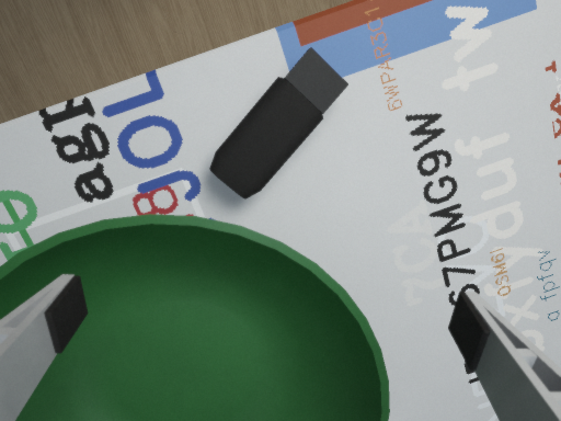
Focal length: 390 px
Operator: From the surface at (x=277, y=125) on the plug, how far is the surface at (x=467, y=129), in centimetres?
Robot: It comes to 7.8 centimeters.
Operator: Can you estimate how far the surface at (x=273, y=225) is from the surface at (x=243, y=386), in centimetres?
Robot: About 7.4 centimeters.
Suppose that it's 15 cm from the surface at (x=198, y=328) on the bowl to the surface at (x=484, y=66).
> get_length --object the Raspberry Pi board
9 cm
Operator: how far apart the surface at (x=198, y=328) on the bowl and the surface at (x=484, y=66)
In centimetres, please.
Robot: The stated value is 15 centimeters.
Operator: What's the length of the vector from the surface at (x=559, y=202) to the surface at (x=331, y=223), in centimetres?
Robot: It comes to 9.7 centimeters.
